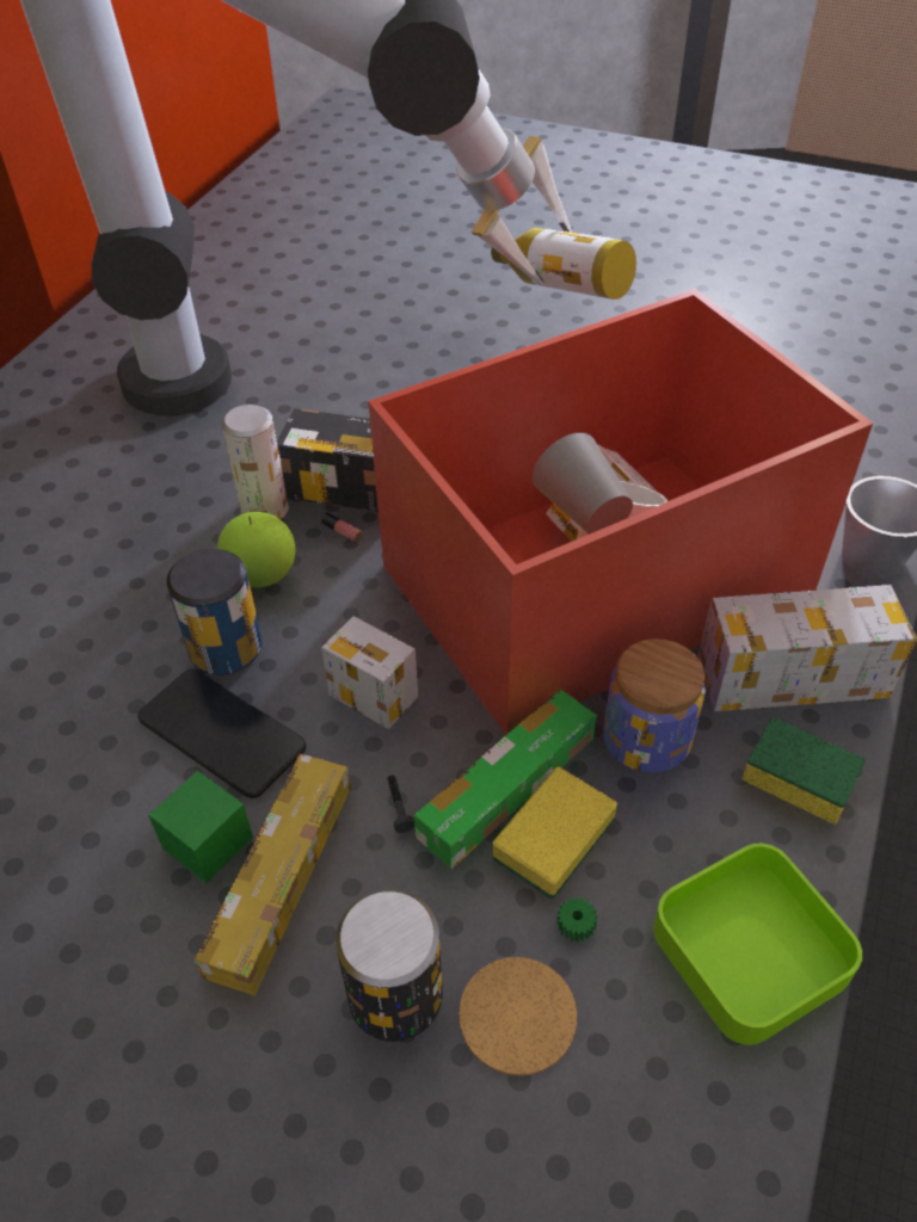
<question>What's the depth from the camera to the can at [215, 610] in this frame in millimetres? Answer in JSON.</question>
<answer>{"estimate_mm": 994}</answer>
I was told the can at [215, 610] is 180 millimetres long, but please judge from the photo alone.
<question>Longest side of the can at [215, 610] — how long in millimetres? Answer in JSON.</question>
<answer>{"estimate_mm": 125}</answer>
